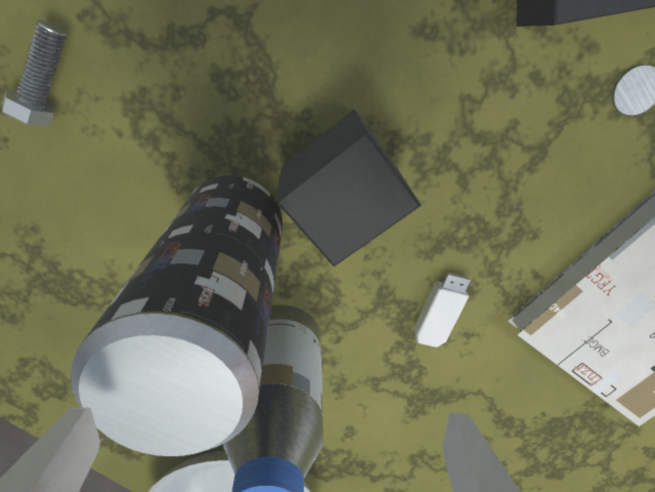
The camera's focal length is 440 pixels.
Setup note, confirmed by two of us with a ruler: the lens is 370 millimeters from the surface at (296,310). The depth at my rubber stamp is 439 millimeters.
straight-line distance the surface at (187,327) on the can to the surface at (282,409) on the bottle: 134 millimeters
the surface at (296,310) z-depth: 370 millimeters
